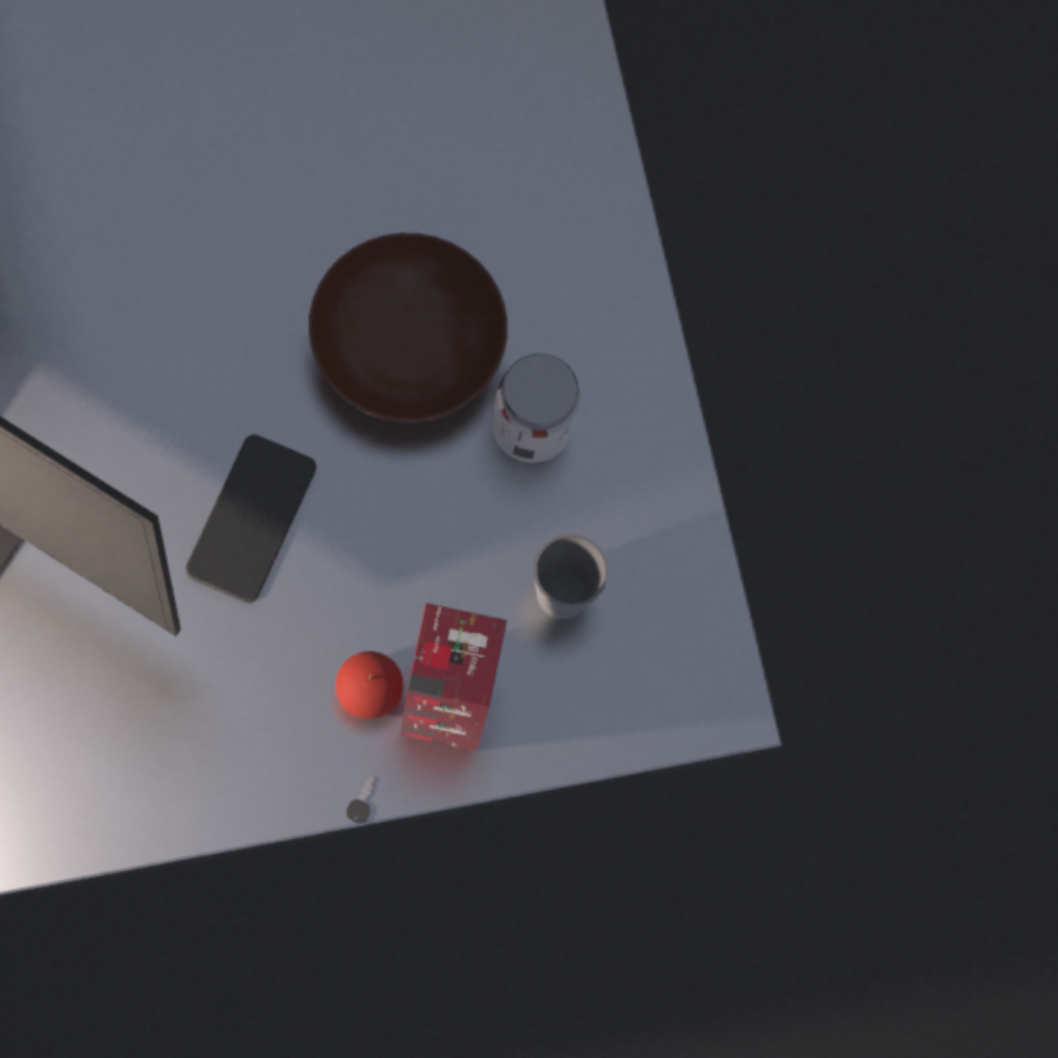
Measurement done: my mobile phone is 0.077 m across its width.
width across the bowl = 0.18 m
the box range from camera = 2.29 m
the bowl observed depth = 2.57 m
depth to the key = 2.45 m
